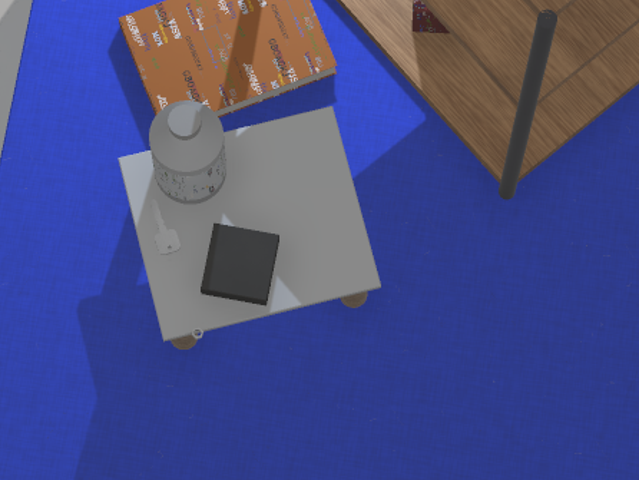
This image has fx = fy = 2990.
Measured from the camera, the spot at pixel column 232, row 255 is 2.83 m away.
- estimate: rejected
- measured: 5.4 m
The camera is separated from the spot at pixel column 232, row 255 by 5.4 m.
